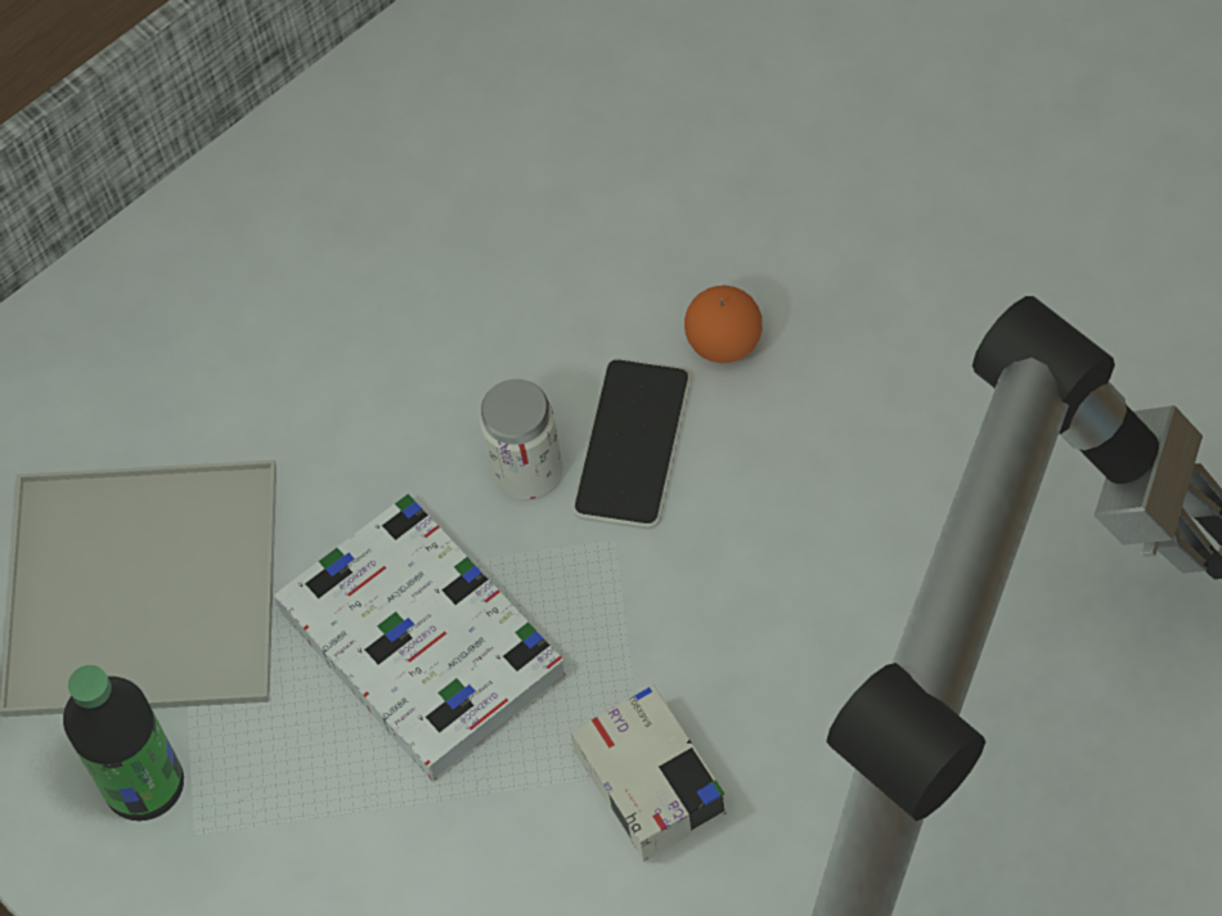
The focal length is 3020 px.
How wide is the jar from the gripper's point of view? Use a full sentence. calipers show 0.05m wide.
The jar has a width of 0.05m.
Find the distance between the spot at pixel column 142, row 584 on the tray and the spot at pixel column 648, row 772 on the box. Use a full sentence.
The direct distance between the spot at pixel column 142, row 584 on the tray and the spot at pixel column 648, row 772 on the box works out to 0.41m.
